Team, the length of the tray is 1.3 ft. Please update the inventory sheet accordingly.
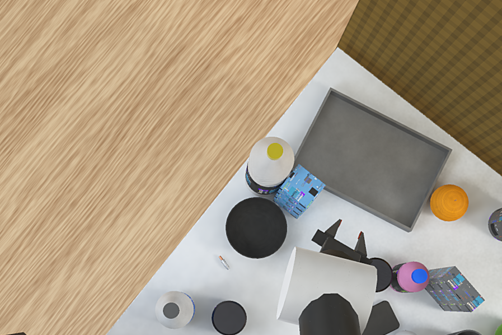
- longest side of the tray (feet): 1.3
